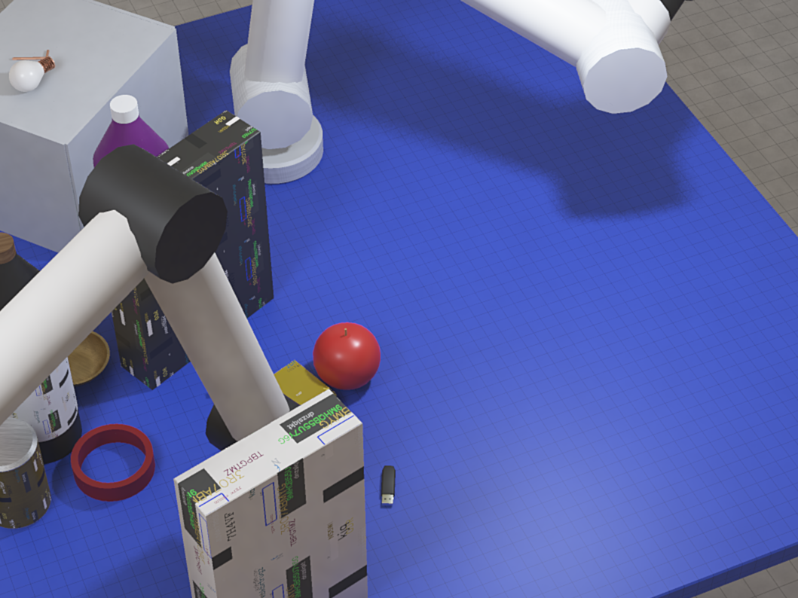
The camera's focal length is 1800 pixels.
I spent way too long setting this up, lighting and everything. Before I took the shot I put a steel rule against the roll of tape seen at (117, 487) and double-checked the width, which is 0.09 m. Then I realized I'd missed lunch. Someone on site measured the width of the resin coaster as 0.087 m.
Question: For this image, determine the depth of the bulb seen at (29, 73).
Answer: Approx. 2.14 m

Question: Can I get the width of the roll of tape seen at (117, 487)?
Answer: 0.09 m

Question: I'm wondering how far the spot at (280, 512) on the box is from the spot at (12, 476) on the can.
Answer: Approx. 0.36 m

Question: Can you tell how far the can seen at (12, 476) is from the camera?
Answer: Approx. 1.89 m

